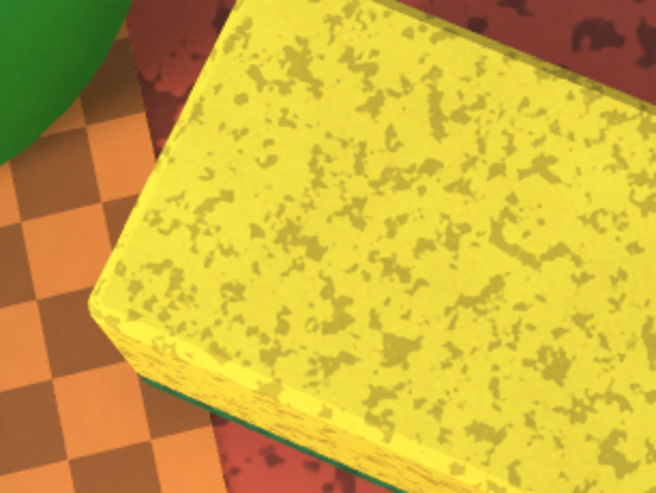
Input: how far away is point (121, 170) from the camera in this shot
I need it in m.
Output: 0.36
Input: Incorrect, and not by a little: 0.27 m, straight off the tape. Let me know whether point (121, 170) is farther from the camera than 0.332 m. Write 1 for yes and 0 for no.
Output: 0
